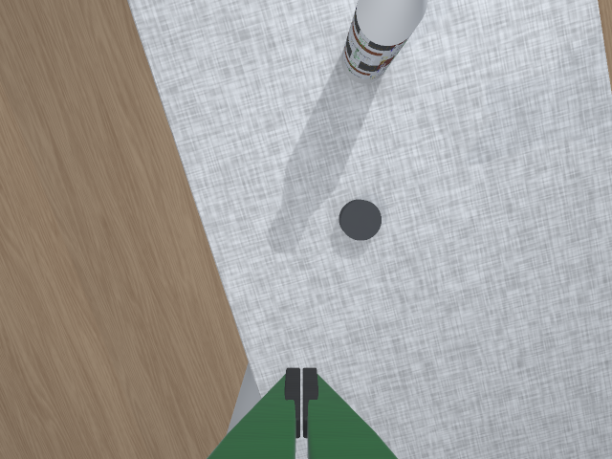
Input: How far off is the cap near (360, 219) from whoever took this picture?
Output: approximately 37 centimetres
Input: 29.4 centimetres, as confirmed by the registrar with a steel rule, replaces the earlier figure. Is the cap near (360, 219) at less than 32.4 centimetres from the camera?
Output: yes
